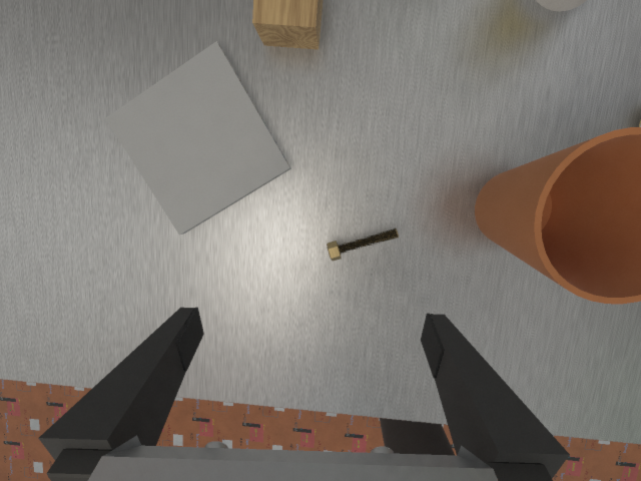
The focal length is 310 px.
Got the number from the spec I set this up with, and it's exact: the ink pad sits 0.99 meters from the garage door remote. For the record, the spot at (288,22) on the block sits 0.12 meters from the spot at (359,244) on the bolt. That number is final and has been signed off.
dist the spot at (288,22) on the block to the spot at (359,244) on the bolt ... 0.12 meters.
